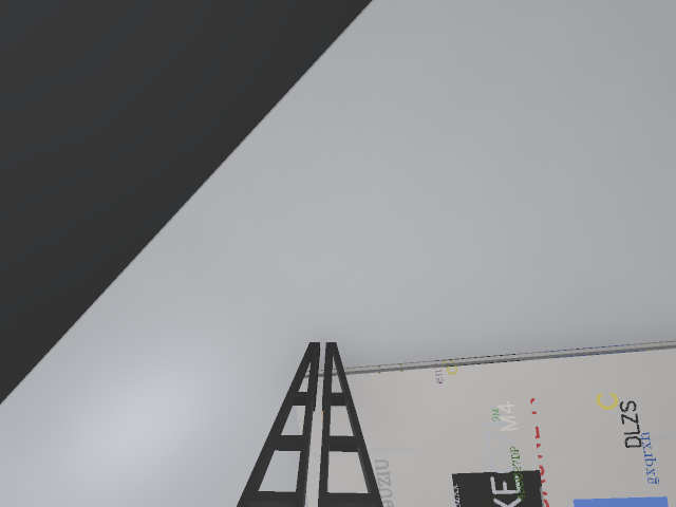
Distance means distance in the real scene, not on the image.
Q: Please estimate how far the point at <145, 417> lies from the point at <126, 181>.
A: approximately 23.6 cm
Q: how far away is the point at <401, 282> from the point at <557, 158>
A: approximately 9 cm
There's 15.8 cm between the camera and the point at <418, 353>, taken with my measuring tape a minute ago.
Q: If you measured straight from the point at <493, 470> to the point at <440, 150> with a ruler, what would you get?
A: approximately 15.6 cm
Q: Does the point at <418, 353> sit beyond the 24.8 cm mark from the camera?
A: no
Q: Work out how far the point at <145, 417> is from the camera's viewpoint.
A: approximately 17.6 cm
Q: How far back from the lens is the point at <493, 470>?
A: approximately 14.4 cm
